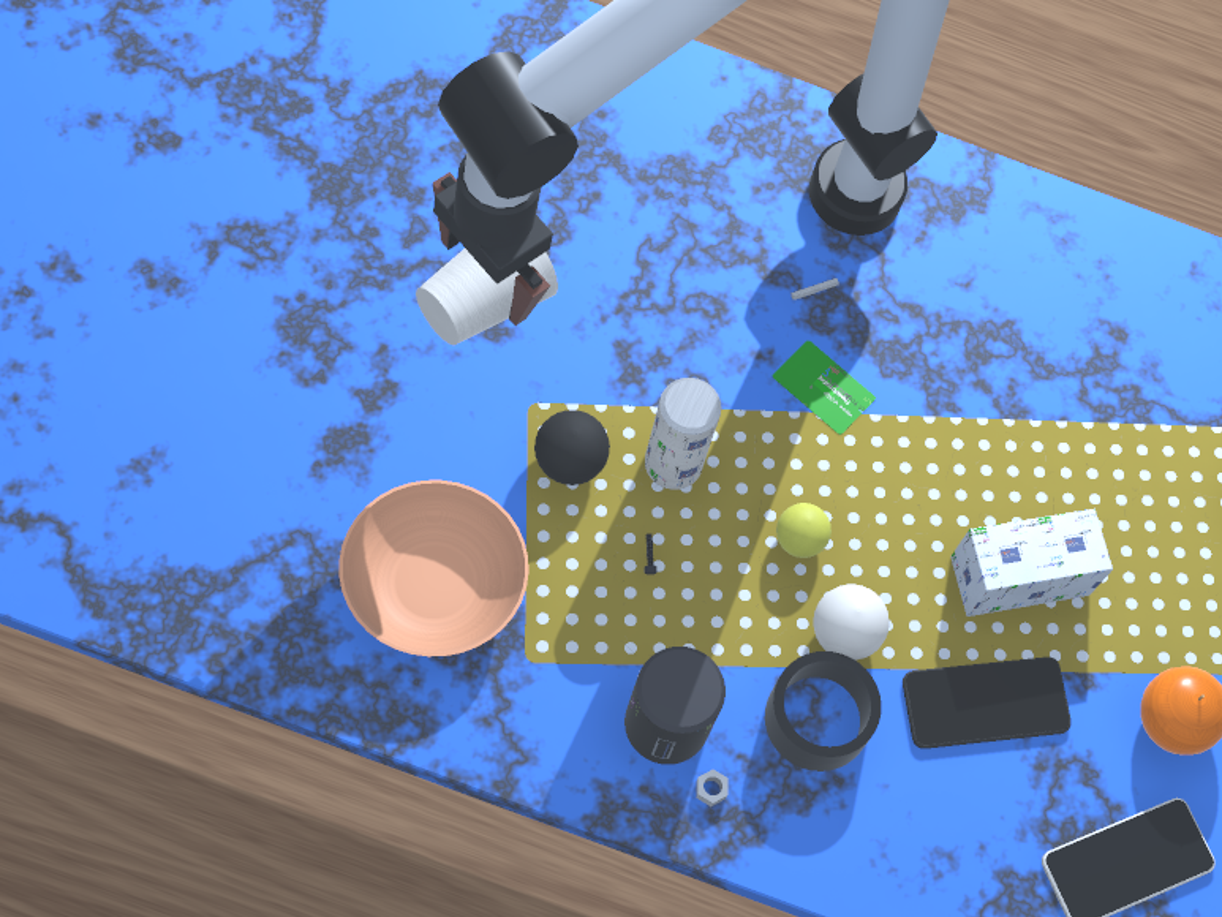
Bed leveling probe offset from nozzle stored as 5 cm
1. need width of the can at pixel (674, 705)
7 cm
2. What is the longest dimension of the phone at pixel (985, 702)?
14 cm
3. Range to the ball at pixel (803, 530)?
187 cm
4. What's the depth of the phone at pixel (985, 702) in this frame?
188 cm
